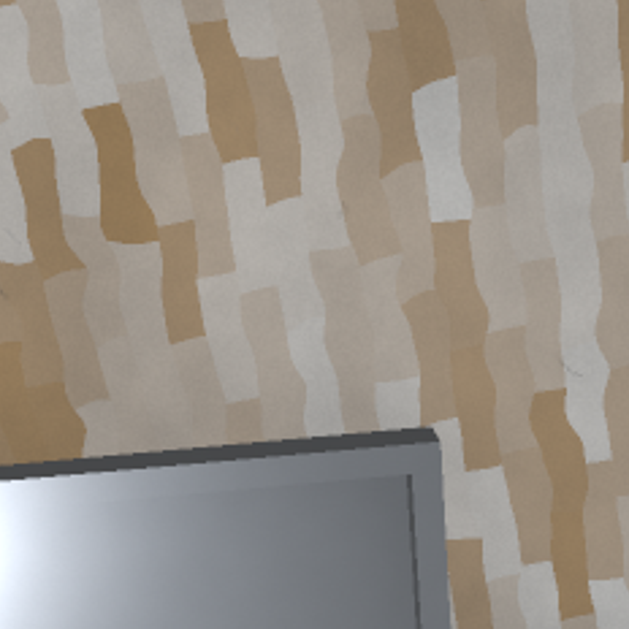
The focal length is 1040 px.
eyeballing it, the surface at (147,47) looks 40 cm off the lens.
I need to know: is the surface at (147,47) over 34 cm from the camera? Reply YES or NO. NO
